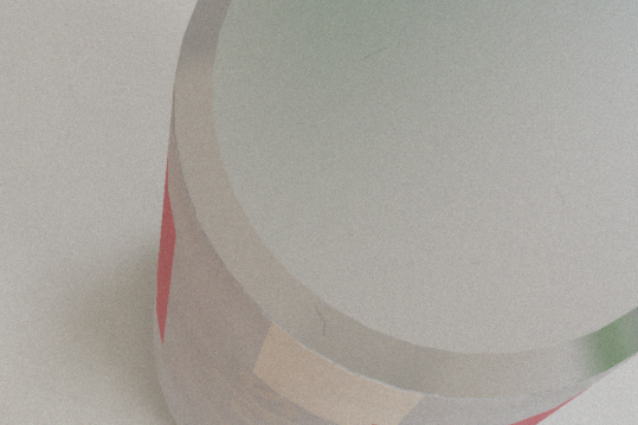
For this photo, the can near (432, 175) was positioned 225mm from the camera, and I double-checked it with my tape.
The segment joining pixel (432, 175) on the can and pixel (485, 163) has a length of 8mm.
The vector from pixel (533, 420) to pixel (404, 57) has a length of 65mm.
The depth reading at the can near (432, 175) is 225mm.
